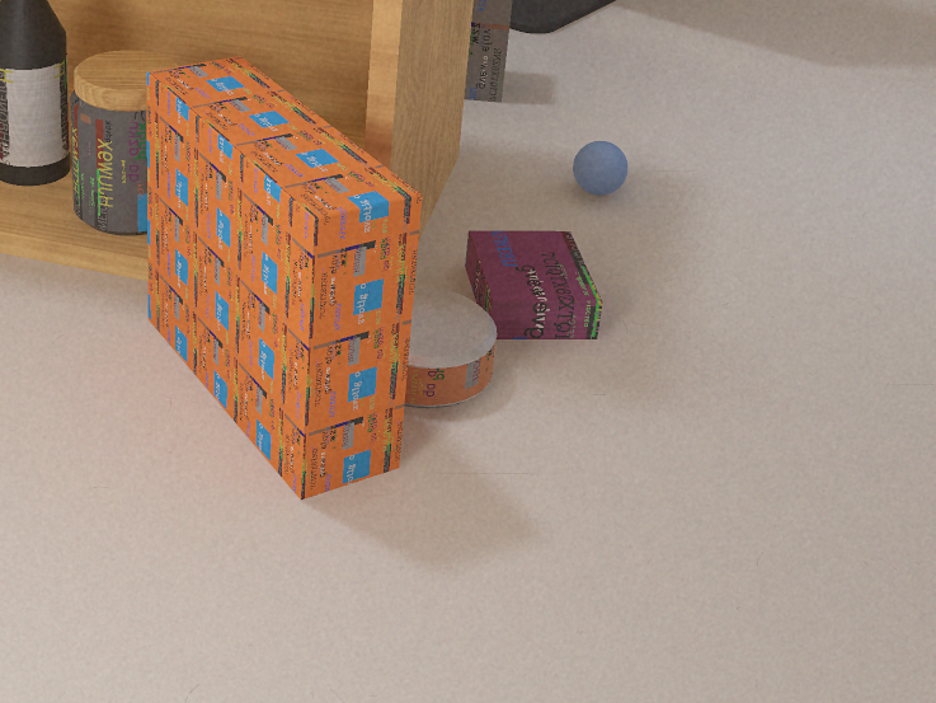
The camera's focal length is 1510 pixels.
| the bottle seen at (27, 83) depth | 1016 millimetres |
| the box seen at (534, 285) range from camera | 934 millimetres |
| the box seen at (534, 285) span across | 76 millimetres |
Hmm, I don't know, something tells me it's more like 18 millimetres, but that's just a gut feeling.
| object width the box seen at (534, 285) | 76 millimetres |
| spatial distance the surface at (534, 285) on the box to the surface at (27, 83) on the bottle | 363 millimetres |
